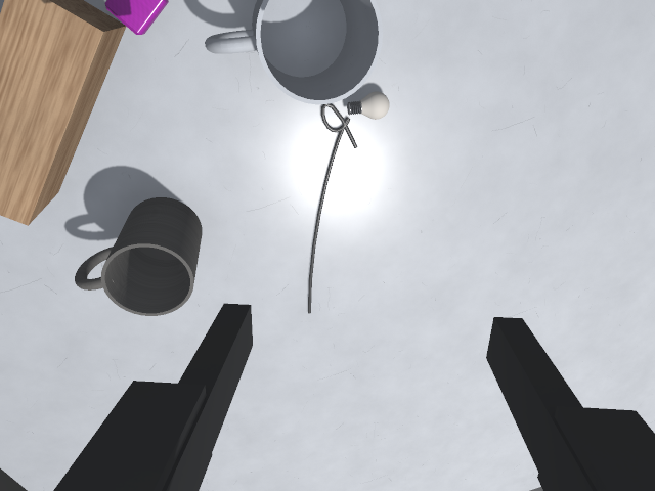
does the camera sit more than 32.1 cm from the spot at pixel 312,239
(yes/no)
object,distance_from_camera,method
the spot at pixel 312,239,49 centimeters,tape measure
yes
